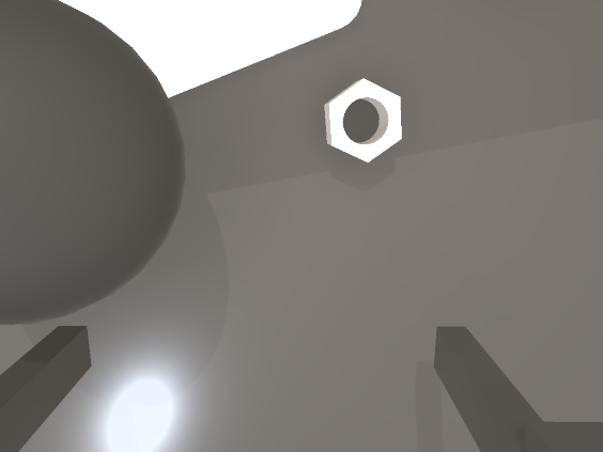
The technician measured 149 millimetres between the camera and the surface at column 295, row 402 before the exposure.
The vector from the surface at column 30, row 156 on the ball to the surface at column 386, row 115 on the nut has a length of 87 millimetres.
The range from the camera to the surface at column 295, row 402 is 149 millimetres.
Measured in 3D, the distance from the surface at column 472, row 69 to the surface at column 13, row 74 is 114 millimetres.
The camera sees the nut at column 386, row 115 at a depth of 120 millimetres.
